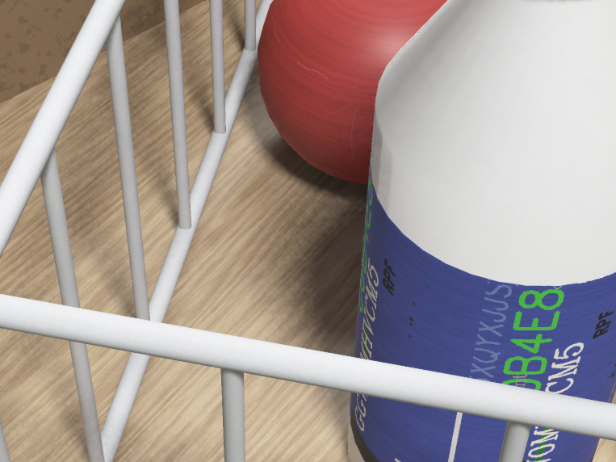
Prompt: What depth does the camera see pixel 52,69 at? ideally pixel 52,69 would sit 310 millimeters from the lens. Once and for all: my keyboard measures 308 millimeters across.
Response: ~470 millimeters

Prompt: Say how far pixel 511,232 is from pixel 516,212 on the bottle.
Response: ~5 millimeters

